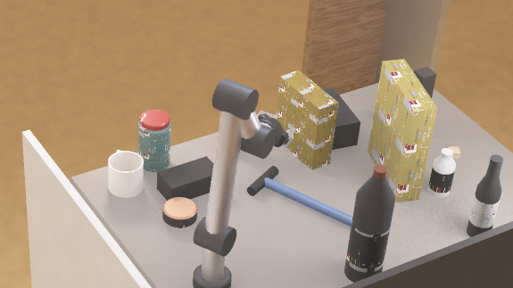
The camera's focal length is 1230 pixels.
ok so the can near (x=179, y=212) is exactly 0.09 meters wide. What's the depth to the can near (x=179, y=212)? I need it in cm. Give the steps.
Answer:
Physical span ≈ 9.0 cm (from the question)
Opposite edges: (162, 212), (196, 212)
Span in pixels = 196 - 162 = 34 px
Depth = focal length * physical span / span in pixels = 1230 * 9.0 / 34 = 325.6 cm
